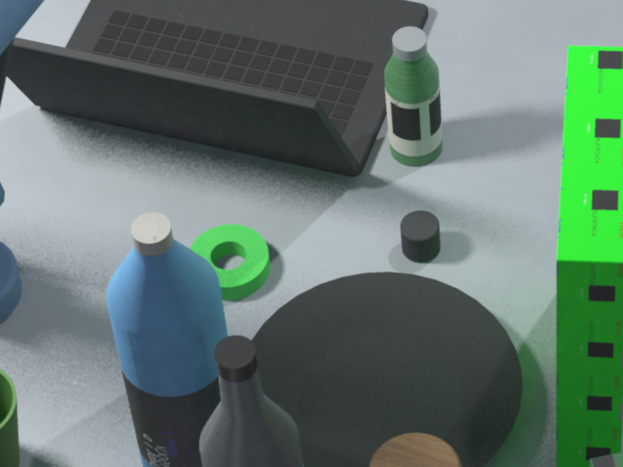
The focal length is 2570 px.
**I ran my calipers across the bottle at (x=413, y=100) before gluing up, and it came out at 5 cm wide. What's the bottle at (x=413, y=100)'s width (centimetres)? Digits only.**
5

